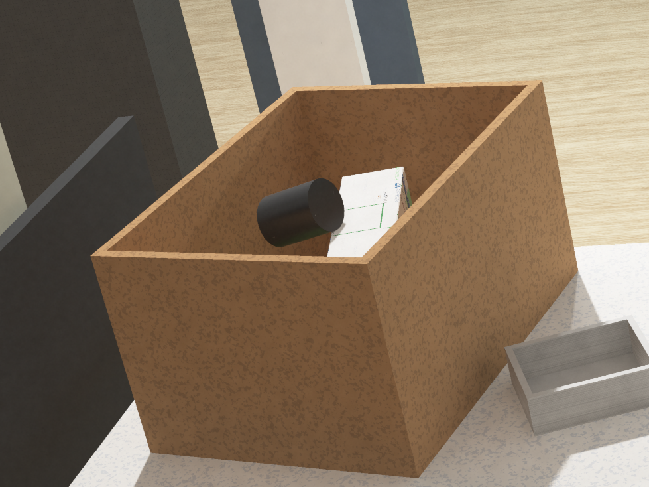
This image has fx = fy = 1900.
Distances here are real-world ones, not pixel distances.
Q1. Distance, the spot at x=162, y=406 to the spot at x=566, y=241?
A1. Close to 1.5 feet.

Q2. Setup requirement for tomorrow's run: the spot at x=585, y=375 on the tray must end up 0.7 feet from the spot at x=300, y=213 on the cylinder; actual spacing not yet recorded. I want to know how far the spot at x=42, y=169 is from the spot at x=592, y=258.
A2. It comes to 7.8 feet.

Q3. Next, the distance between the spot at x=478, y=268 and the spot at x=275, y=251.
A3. It comes to 1 foot.

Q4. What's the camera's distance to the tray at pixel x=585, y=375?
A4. 6 feet from the camera.

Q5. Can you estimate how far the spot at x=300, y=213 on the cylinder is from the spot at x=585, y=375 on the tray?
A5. Straight line: 1 foot.

